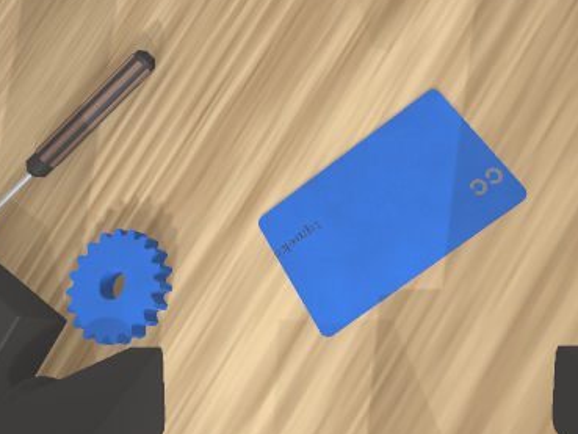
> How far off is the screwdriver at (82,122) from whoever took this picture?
About 0.26 m
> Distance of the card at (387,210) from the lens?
About 0.202 m
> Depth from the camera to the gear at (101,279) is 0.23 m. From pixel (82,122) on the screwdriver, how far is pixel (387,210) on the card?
About 0.146 m
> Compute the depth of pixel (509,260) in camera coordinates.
About 0.179 m
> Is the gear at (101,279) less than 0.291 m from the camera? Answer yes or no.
Yes
